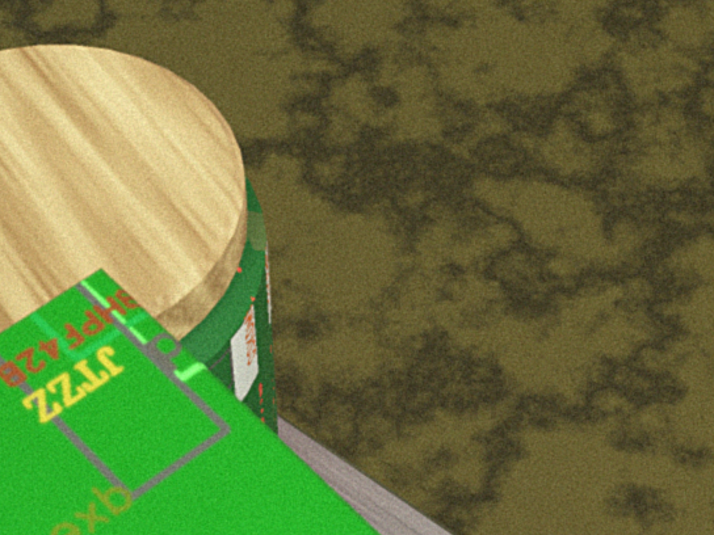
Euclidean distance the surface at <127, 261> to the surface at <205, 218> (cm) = 2
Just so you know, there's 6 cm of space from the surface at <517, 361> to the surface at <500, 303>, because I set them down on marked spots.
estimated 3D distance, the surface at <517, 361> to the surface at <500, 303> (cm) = 6
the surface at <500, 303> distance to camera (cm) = 148
